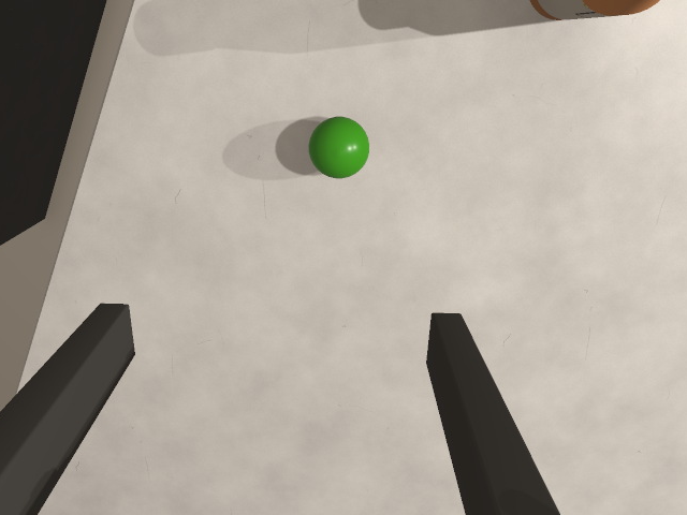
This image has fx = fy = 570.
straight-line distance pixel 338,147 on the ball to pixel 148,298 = 0.196 meters.
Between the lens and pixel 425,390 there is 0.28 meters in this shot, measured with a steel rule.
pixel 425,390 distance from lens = 0.28 meters.
